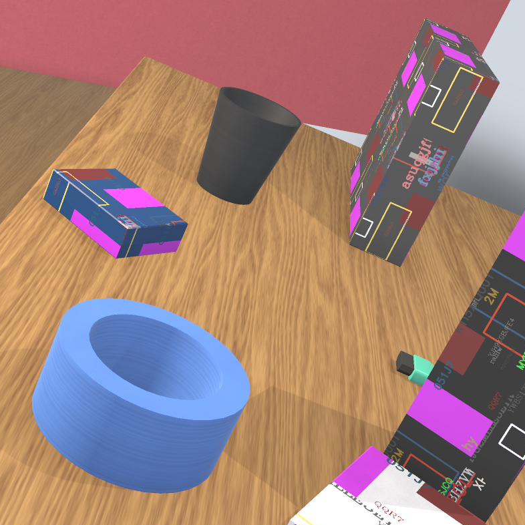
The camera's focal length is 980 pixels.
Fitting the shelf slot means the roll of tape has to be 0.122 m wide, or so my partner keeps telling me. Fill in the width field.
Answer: Looks like 0.102 m.
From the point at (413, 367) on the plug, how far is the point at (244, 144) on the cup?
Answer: Roughly 0.272 m in a straight line.
